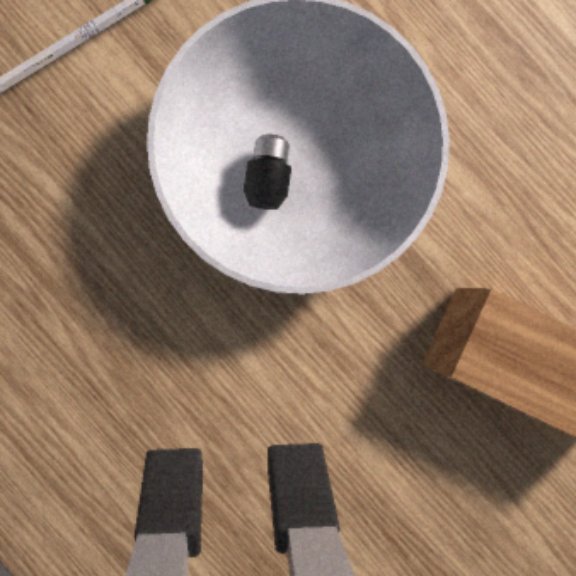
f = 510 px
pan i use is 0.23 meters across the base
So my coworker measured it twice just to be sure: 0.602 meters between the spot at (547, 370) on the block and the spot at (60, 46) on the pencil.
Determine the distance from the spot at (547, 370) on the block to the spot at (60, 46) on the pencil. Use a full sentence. Measured in 3D, the distance from the spot at (547, 370) on the block to the spot at (60, 46) on the pencil is 0.602 meters.
